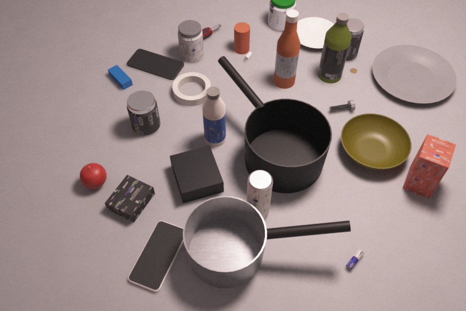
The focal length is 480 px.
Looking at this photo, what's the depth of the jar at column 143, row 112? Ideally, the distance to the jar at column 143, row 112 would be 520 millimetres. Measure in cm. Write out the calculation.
True size ≈ 7.1 cm
Edges: (129, 116), (157, 109)
Apparent size = √((157 - 129)² + (116 - 109)²) = 29 px
Depth = focal length × true size / apparent size = 480 × 7.1 / 29 = 117.5 cm
